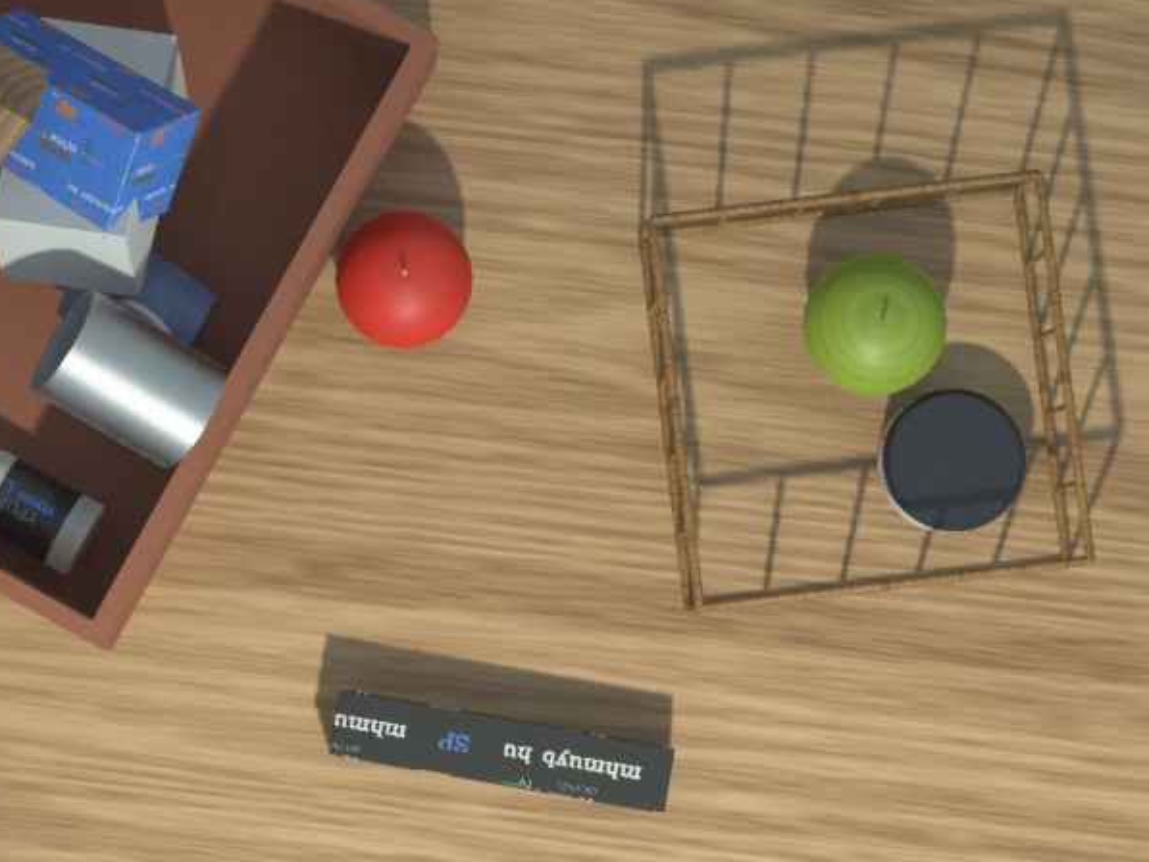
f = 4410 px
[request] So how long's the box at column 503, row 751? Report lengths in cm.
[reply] Maybe 20 centimeters.
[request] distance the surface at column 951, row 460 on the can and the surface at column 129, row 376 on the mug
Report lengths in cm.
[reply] About 49 centimeters apart.
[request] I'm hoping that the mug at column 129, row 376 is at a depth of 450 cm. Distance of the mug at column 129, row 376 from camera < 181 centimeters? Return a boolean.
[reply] False
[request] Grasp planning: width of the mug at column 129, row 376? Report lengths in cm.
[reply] About 7 centimeters across.
